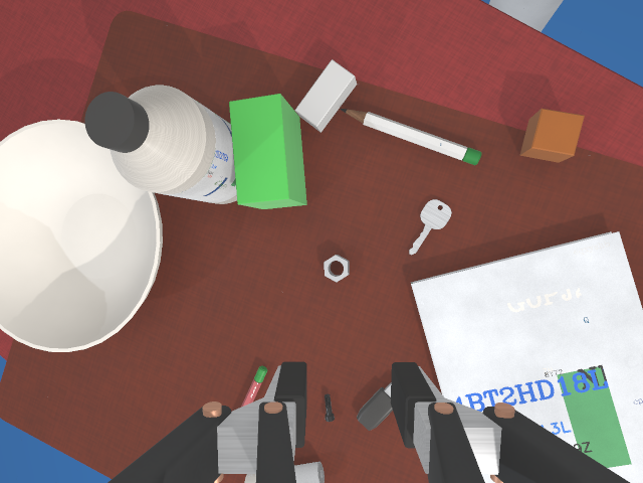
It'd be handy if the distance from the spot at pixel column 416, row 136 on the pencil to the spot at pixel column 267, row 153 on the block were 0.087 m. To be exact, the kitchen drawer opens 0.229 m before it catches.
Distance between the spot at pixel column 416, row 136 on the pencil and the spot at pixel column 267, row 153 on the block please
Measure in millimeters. 117
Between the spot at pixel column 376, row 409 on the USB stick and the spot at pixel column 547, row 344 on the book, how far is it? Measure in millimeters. 138
